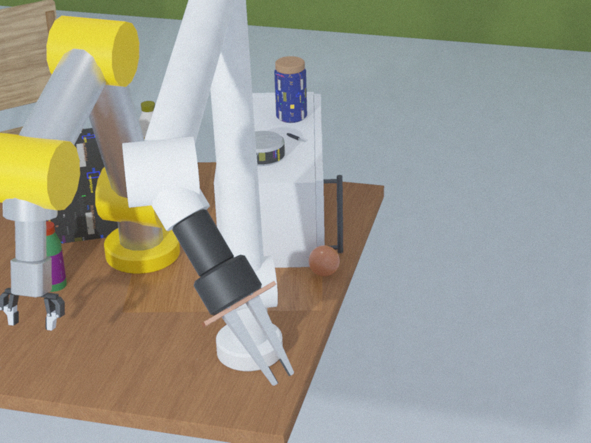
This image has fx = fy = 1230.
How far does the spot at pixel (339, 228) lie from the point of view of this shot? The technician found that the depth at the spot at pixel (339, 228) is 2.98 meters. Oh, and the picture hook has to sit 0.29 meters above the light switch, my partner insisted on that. 2.98 meters
